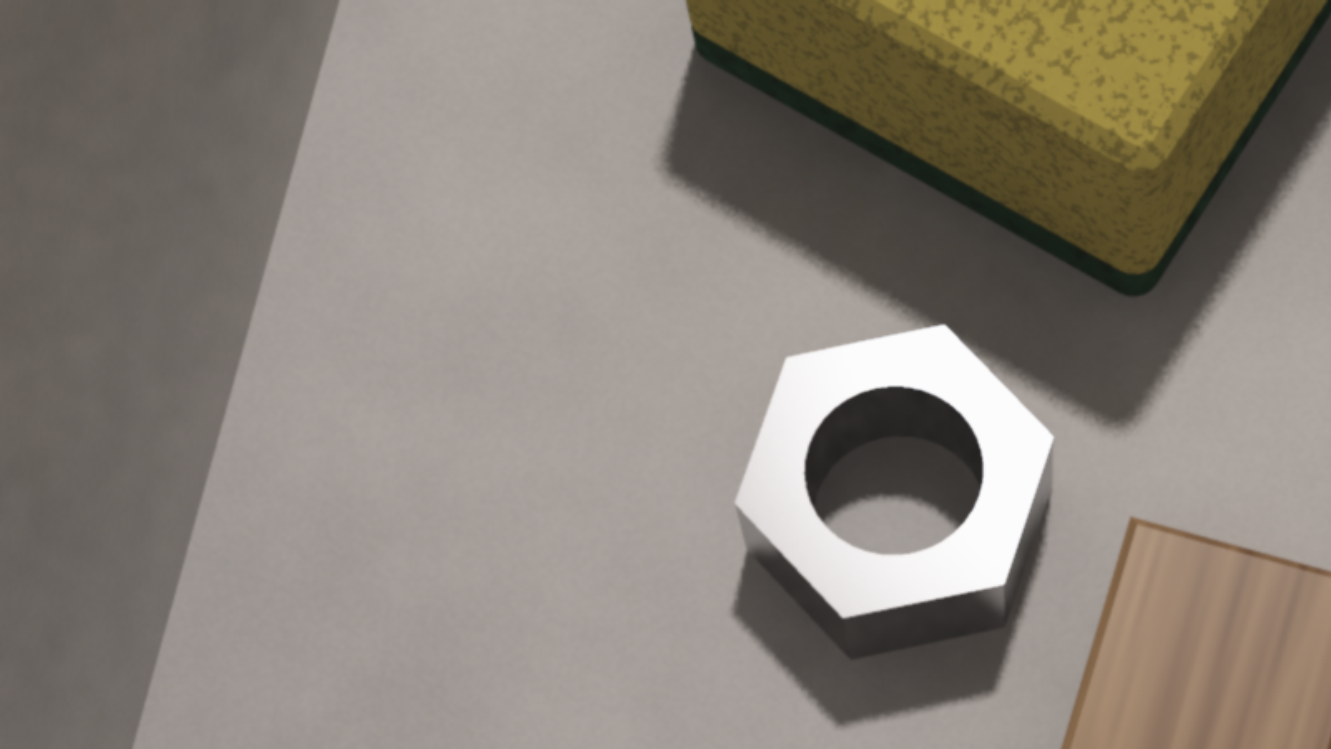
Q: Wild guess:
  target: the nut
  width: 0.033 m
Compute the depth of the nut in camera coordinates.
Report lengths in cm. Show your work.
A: Real size: about 3.6 cm
Edge pixels: (741, 525), (1050, 460)
Size in the image = sqrt((1050 - 741)^2 + (525 - 460)^2) = 316 px
Focal length: about 3600 px
Depth = focal length * real size / size in the image = 3600 * 3.6 / 316 = 41.0 cm
